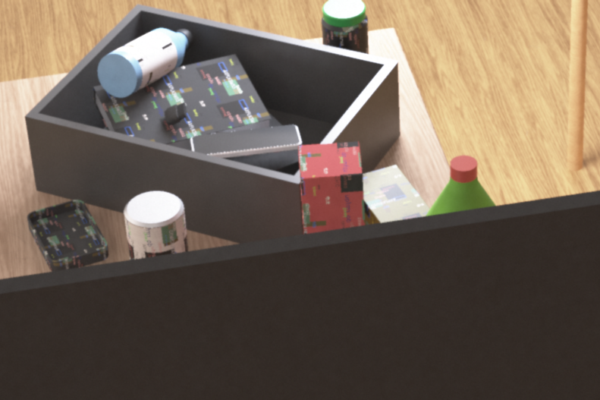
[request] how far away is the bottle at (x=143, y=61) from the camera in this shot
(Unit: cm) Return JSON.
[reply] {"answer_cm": 291}
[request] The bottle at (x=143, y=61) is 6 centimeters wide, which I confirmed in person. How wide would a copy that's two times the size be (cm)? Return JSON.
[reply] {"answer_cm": 12}
